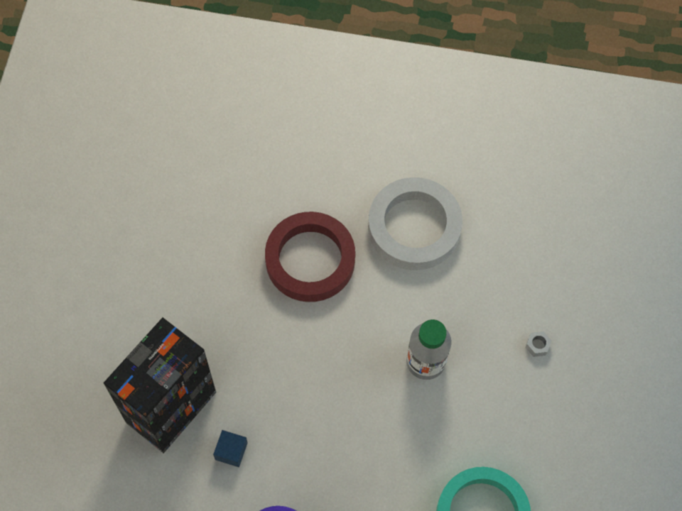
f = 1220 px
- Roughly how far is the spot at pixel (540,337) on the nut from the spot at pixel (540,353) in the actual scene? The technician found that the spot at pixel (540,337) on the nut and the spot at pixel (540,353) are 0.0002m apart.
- That 0.0002m doesn't fit this picture. I'd estimate 0.02m.
